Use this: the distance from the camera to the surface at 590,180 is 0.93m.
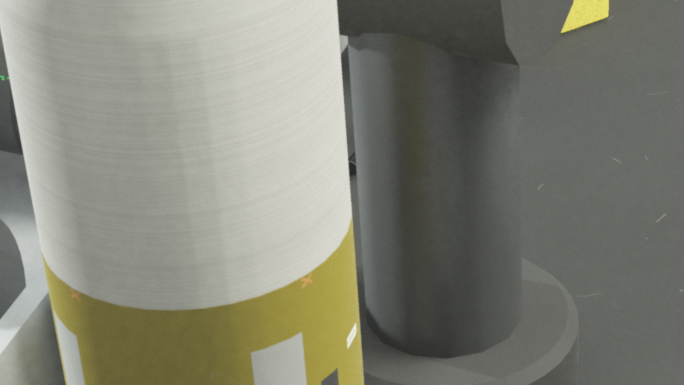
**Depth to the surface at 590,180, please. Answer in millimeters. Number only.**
930

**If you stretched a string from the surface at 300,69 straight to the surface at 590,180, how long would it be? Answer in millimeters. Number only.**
448

